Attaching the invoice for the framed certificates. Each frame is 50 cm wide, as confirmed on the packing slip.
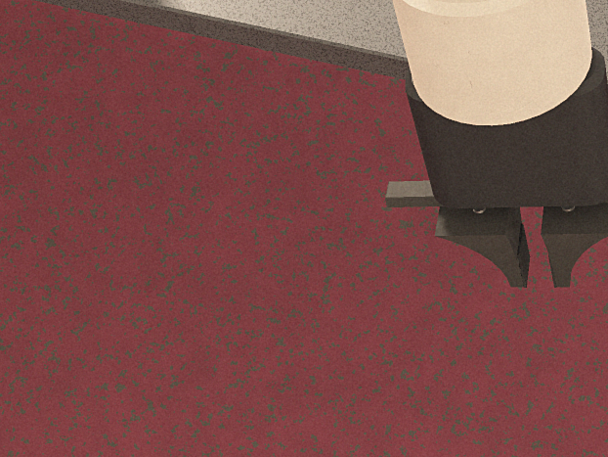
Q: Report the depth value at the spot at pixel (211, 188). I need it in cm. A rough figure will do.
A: 187 cm
